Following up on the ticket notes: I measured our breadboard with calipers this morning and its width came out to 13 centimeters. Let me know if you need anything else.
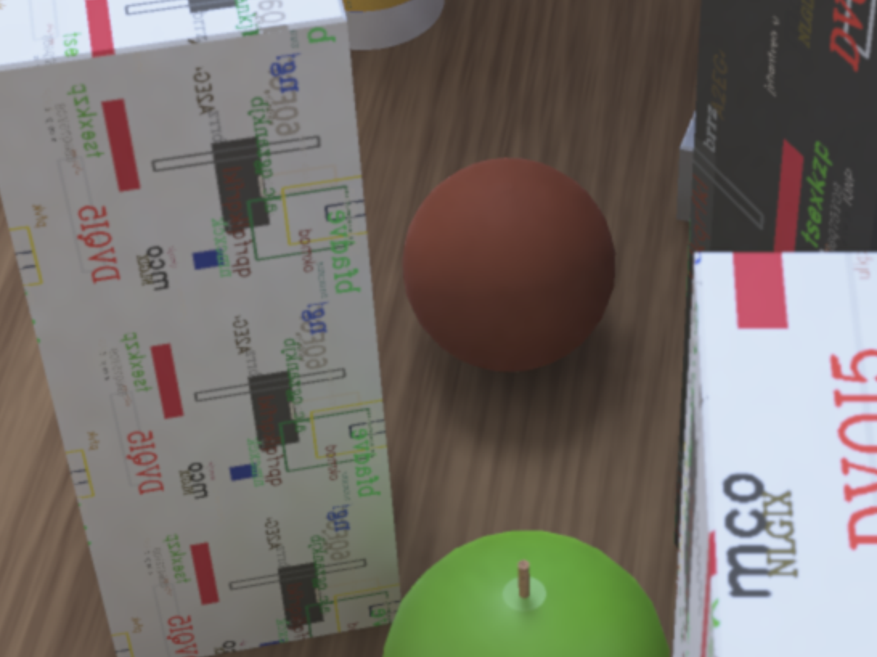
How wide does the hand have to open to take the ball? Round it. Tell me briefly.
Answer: 6 centimeters
